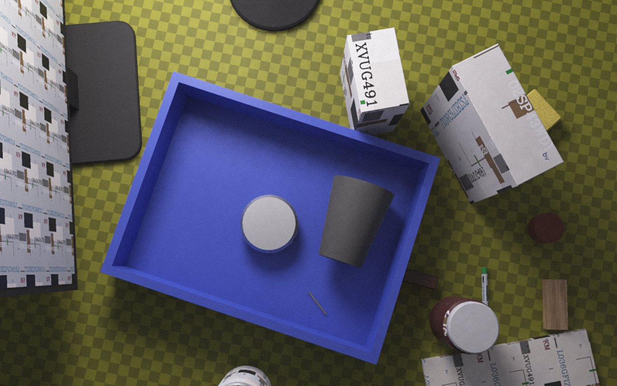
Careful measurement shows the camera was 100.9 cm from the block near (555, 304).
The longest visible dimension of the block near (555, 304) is 7.7 cm.
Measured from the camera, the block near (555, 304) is 100.9 cm away.
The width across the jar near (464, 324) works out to 7.5 cm.
